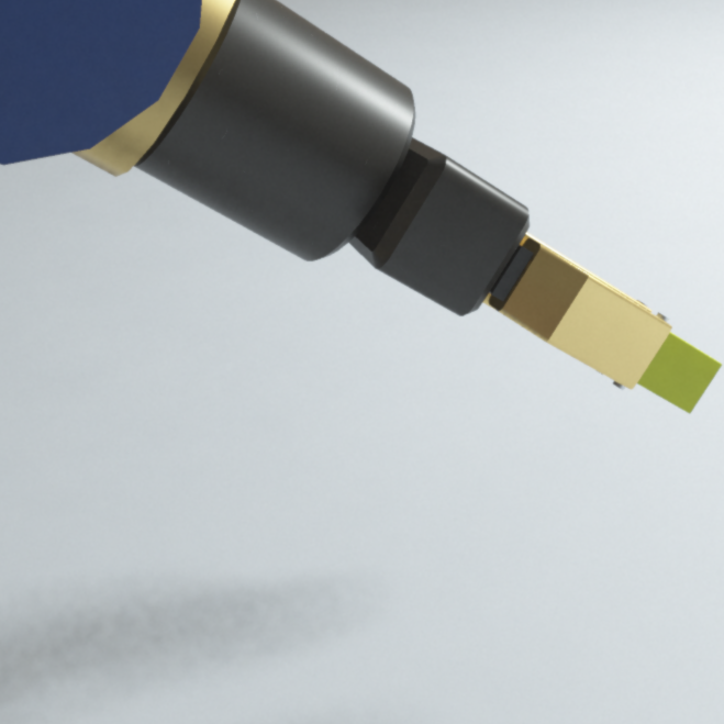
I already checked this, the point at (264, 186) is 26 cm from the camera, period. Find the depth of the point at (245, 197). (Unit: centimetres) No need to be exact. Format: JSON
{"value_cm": 26}
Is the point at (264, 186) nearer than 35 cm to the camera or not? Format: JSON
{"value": true}
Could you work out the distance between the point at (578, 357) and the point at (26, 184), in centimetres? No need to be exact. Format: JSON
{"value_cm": 57}
